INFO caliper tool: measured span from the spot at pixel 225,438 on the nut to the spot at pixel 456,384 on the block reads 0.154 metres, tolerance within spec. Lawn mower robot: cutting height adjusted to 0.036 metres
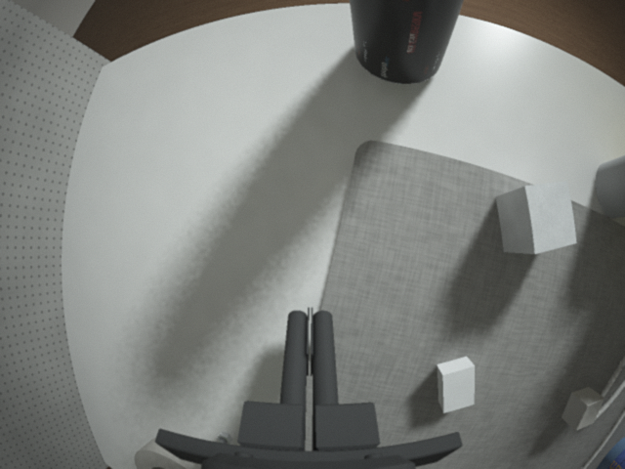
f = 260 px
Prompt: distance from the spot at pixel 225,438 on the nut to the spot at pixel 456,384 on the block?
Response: 0.154 metres

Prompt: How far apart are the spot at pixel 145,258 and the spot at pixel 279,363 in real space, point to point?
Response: 0.116 metres

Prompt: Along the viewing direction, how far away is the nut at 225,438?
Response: 0.137 metres

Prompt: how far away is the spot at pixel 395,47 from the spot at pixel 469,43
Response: 0.081 metres

